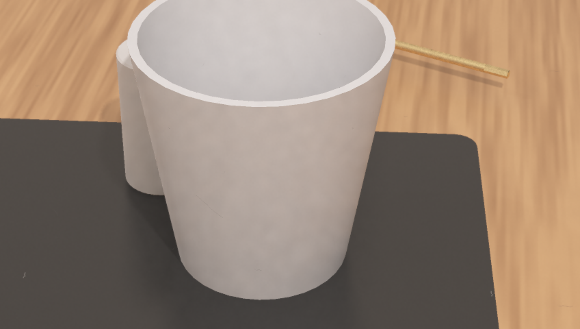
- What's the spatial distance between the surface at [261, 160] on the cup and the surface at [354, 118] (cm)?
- approx. 3.1 cm
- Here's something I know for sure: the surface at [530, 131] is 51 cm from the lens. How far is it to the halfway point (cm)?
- 25.5 cm
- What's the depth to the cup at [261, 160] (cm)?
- approx. 38.3 cm
